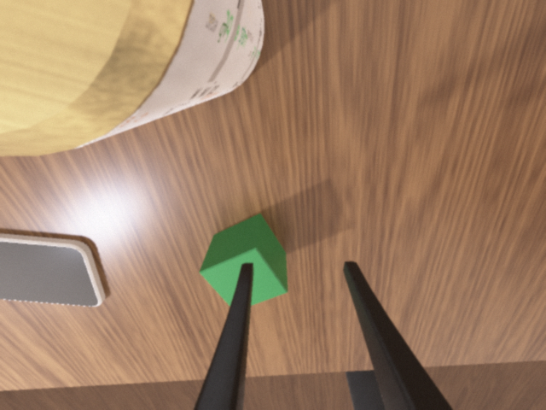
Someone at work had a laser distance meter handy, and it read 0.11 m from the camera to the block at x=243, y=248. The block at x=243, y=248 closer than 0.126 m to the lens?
Yes.

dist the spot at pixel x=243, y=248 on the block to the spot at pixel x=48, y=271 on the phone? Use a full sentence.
Between the spot at pixel x=243, y=248 on the block and the spot at pixel x=48, y=271 on the phone, the distance is 0.131 m.

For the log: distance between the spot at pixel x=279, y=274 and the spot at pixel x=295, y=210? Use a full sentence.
The segment joining the spot at pixel x=279, y=274 and the spot at pixel x=295, y=210 has a length of 0.035 m.

